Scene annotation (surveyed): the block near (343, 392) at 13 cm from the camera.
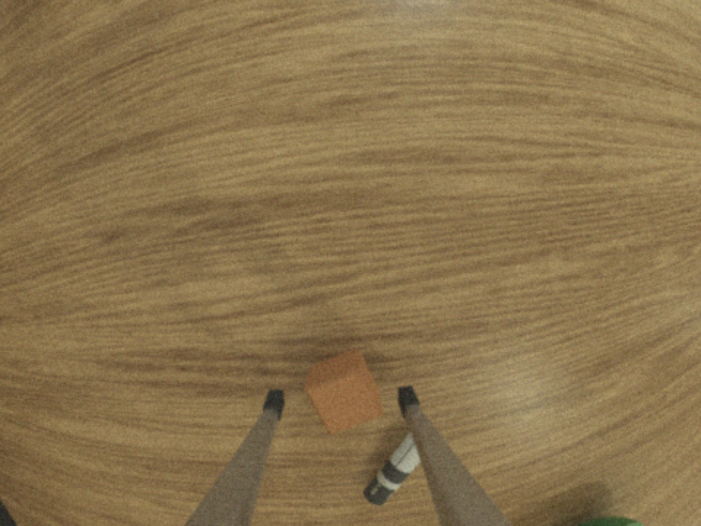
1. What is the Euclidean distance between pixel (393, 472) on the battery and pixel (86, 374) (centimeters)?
~18.9 cm.
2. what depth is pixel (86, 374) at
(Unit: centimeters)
~15.5 cm.
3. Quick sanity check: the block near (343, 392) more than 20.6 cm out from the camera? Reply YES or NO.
NO.
